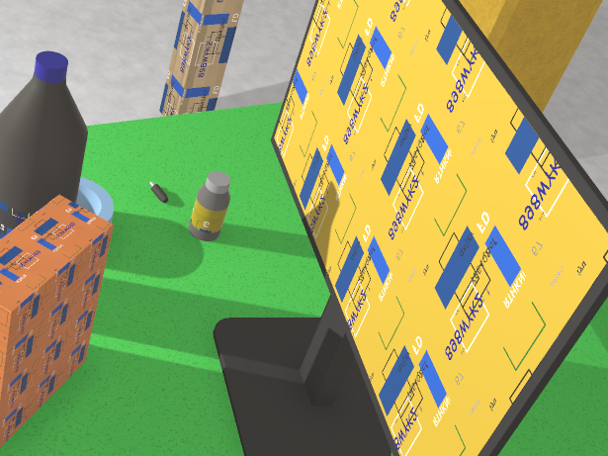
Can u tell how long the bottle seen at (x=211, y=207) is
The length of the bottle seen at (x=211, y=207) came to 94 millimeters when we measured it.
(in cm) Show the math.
Physical size = 9.4 cm (from the question)
So the length is 9.4 cm.
